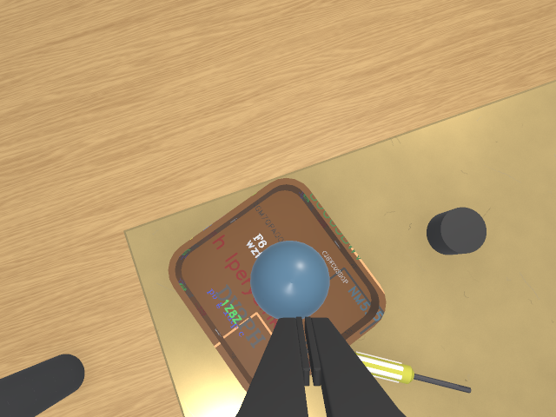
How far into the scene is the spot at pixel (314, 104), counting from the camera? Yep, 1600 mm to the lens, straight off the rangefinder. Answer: 1600 mm
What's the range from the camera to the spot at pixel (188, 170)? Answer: Approx. 1557 mm
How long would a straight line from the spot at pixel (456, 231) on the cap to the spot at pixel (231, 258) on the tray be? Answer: Approx. 240 mm
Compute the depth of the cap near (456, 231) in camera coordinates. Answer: Approx. 486 mm
